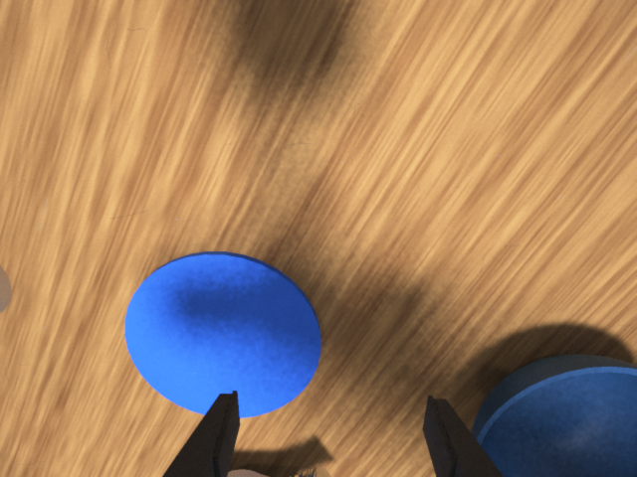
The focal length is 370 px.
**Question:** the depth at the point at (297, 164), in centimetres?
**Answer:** I'd estimate 16.2 centimetres.

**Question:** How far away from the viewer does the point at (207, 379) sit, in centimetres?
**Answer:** It's about 20 centimetres away.

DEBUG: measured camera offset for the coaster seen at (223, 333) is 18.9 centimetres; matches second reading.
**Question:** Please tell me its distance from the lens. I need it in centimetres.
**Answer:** I'll go with the given 18.9 centimetres.

